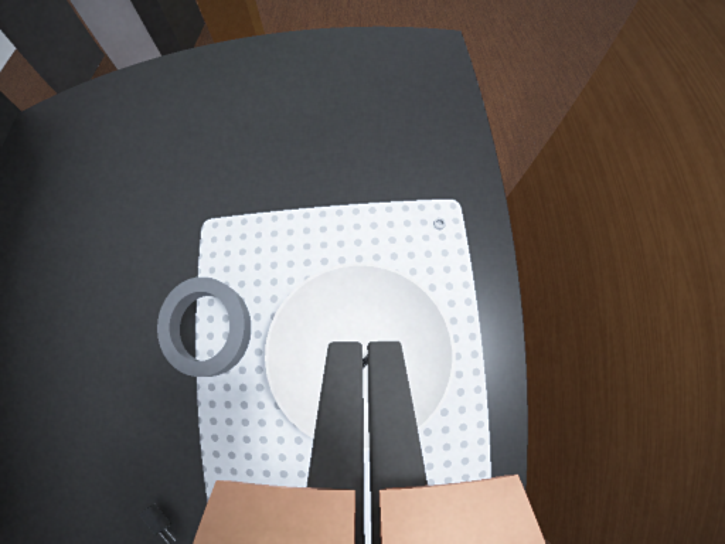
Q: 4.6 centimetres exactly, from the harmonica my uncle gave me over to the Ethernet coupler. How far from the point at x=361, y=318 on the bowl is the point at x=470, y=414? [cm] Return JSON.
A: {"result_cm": 15.7}
